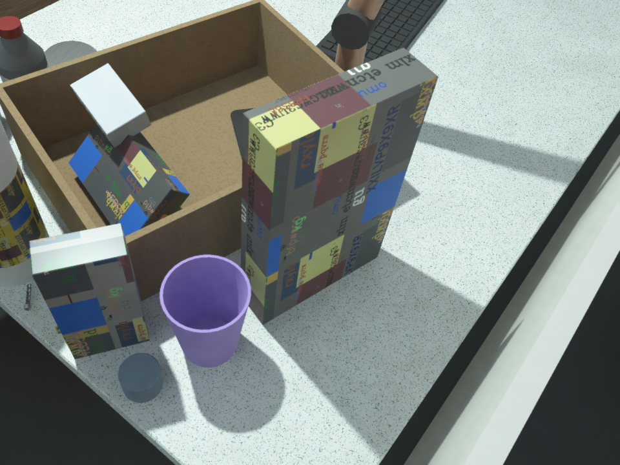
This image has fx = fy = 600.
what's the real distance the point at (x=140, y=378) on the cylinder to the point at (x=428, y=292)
About 36.4 cm apart.

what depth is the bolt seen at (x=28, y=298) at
69.5 cm from the camera.

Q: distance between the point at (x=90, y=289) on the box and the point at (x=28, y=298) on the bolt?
Close to 17.5 cm.

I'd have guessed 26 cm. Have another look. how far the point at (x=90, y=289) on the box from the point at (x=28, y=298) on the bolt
Looks like 17.5 cm.

